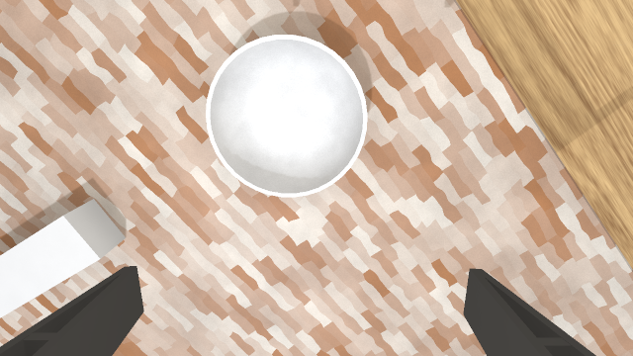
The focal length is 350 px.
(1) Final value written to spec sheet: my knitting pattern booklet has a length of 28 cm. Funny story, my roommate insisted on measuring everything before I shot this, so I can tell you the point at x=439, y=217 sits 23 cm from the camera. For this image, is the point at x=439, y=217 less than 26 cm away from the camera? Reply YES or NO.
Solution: YES
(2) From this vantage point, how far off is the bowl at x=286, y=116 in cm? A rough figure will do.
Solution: 21 cm
